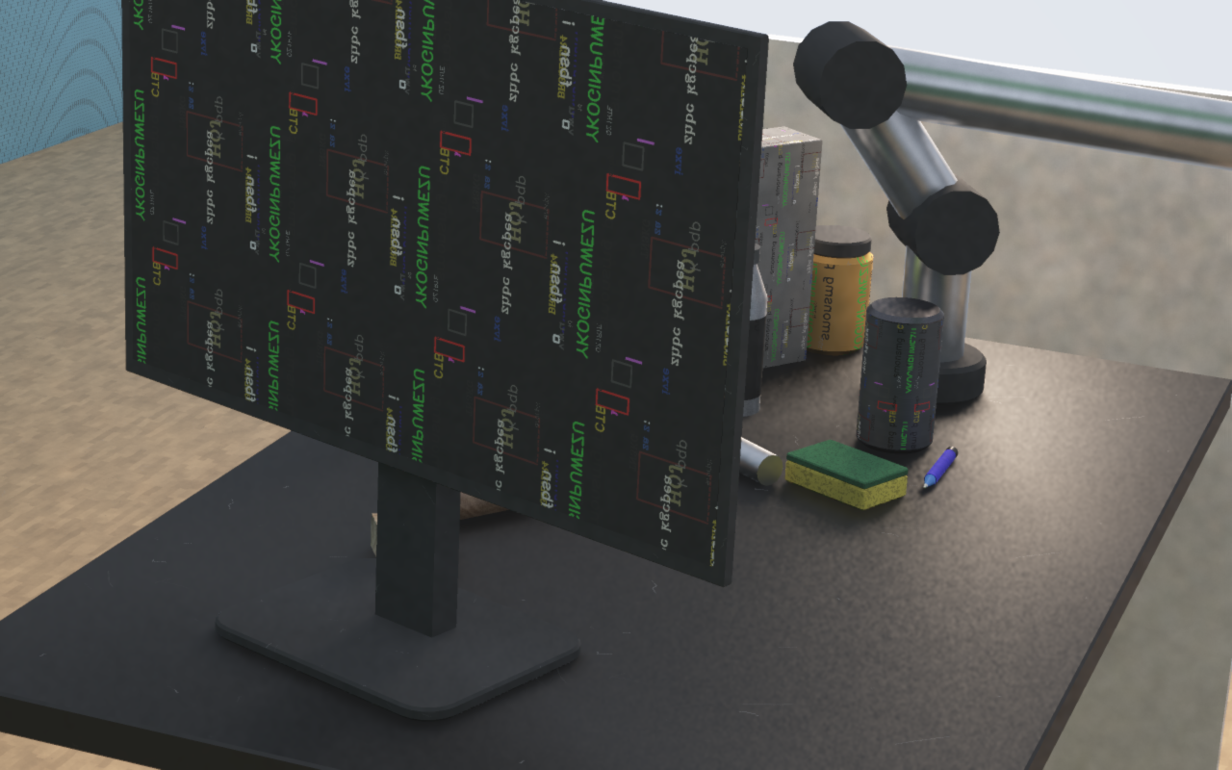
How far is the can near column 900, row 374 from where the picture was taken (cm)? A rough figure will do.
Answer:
225
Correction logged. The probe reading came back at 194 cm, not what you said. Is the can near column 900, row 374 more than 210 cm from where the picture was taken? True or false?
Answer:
false
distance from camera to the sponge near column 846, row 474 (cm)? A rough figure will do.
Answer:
186
